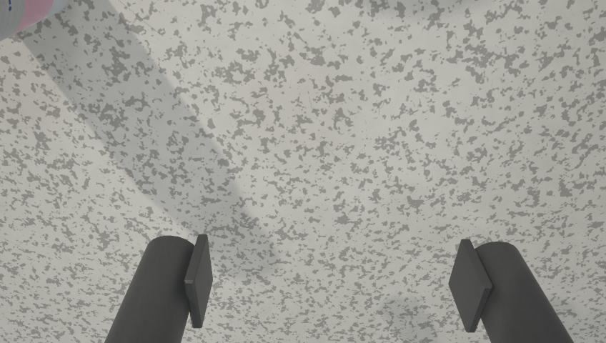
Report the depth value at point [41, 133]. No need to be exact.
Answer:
~21 cm
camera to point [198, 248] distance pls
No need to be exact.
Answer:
~10 cm
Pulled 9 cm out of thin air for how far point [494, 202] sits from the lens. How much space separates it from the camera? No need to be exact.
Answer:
~22 cm
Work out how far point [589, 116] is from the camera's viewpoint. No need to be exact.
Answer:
~20 cm
